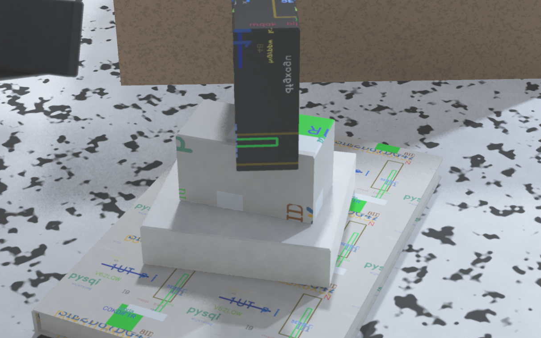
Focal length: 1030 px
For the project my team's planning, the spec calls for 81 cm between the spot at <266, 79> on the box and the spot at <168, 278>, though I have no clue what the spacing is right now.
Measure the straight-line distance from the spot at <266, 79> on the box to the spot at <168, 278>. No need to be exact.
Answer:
11 cm.
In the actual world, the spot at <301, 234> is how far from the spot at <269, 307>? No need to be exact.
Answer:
4 cm.
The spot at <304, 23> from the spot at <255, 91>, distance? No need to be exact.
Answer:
23 cm.
